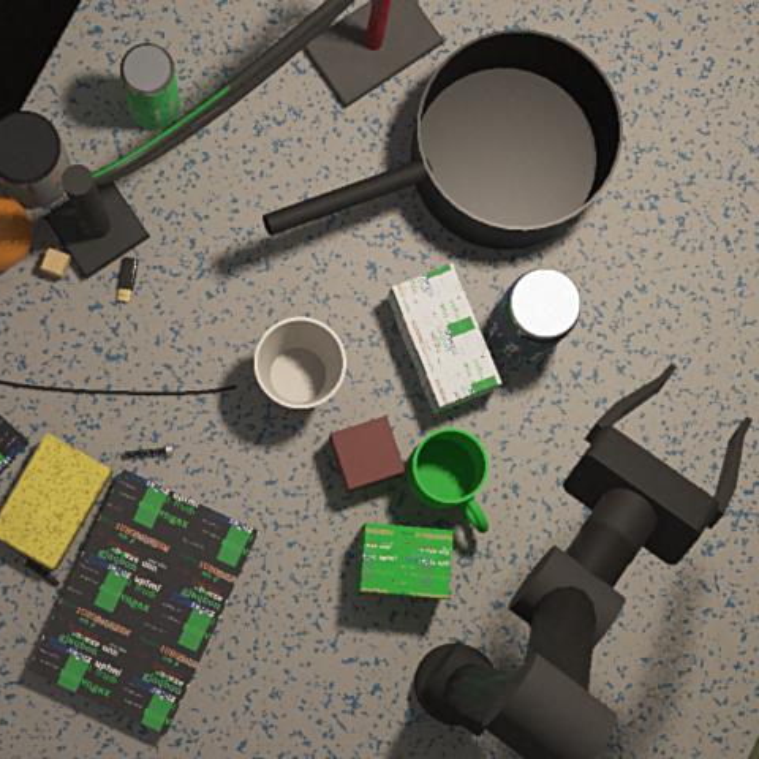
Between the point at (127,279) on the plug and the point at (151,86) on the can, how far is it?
Somewhere around 0.7 ft.
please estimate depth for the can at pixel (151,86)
I'd say 5.8 ft.
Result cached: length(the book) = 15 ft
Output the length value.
About 0.7 ft, going by the photo. Is 15 ft a typo?
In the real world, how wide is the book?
0.5 ft or so.
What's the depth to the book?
I'd say 5.9 ft.
